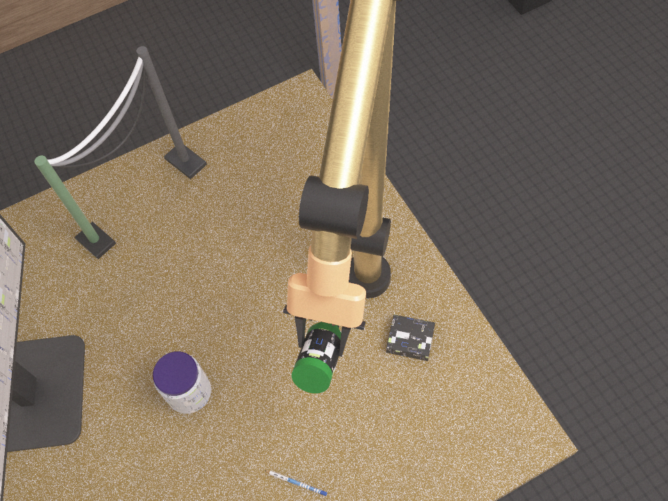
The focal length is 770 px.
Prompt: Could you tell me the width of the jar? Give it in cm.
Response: 8.6 cm

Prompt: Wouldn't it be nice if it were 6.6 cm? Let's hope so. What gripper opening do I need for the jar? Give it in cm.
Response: 8.6 cm

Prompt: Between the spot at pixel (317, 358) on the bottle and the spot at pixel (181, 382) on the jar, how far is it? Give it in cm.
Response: 38 cm

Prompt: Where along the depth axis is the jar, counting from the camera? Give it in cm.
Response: 137.9 cm

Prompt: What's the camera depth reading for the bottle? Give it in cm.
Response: 110.2 cm

